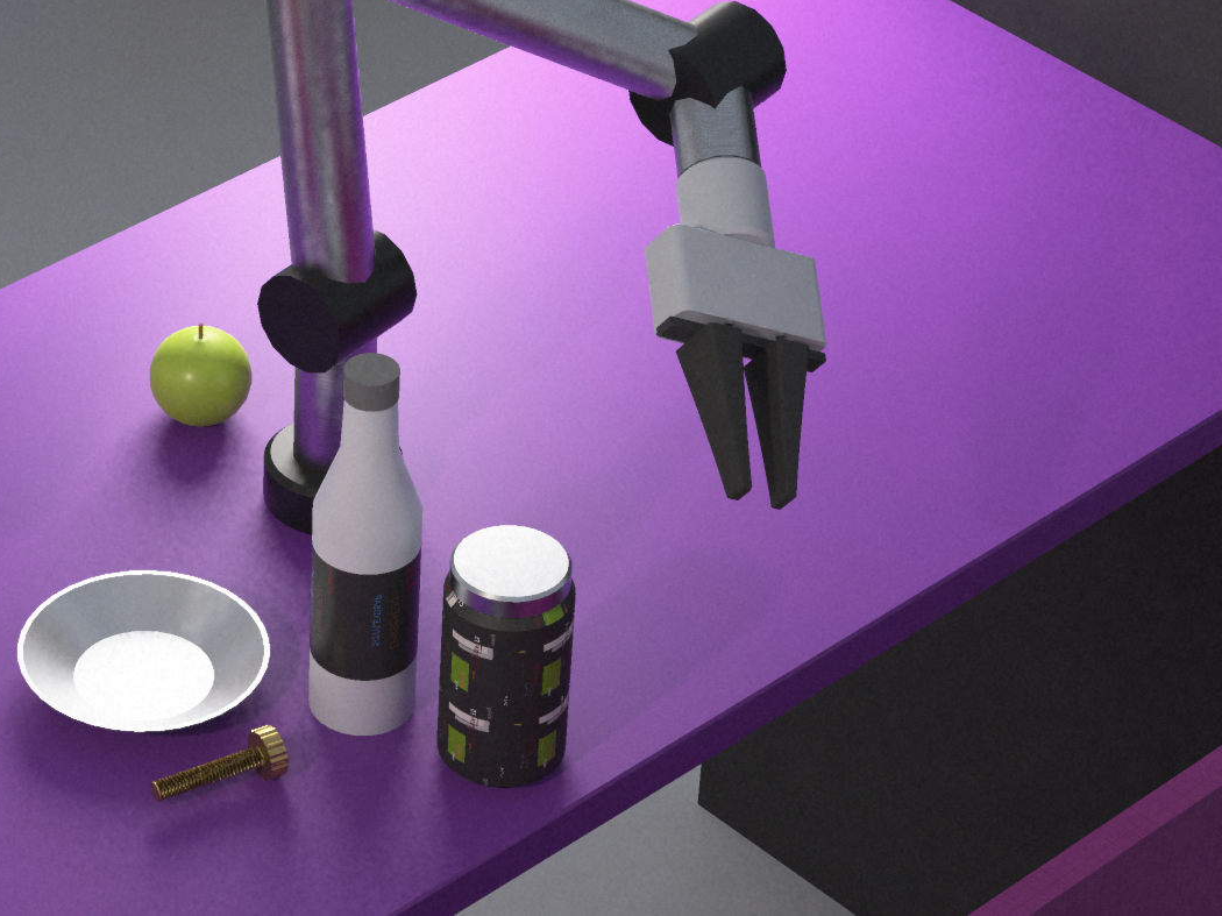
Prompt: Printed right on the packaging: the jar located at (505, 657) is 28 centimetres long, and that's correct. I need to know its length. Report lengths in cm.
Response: 28 centimetres

